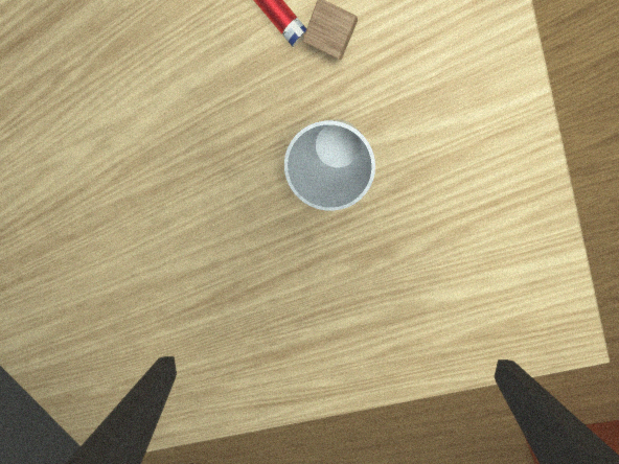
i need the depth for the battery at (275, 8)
Depth: 0.318 m.
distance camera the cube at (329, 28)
0.305 m or so.
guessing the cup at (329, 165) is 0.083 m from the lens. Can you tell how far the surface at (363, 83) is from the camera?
Looks like 0.353 m.
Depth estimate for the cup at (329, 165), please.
0.39 m from the camera.
